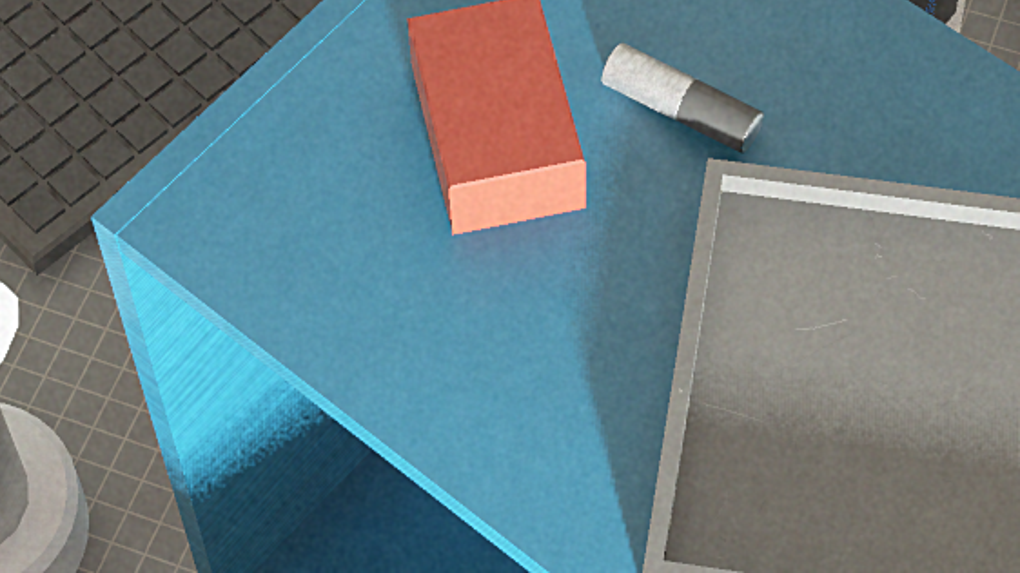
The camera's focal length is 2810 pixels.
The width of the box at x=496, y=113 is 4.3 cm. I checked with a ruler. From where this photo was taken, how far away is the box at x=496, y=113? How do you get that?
Physical span = 4.3 cm, as given
Edges: (427, 129), (565, 96)
Span in the image = sqrt((565 - 427)^2 + (129 - 96)^2) = 142 px
Distance = focal length * physical span / span in the image = 2810 * 4.3 / 142 = 85.1 cm
